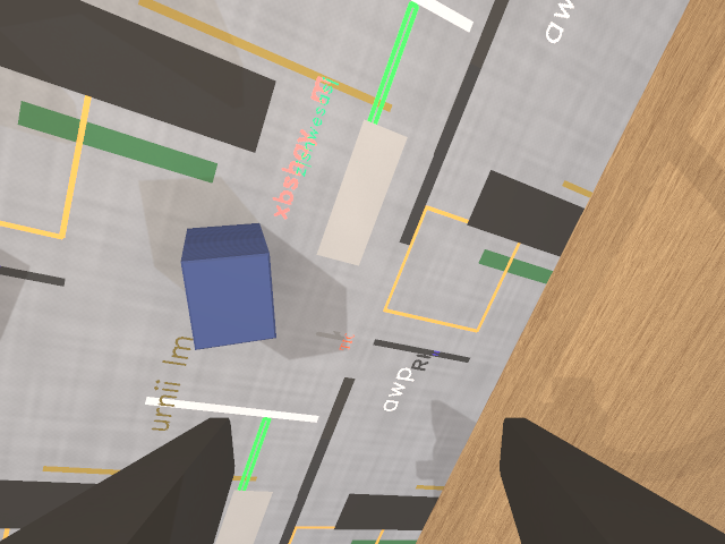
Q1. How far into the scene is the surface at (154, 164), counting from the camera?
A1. 16.6 cm

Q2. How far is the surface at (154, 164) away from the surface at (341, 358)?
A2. 12.1 cm

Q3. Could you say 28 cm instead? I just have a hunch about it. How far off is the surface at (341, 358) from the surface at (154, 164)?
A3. 12.1 cm

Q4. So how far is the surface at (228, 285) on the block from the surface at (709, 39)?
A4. 122.9 cm

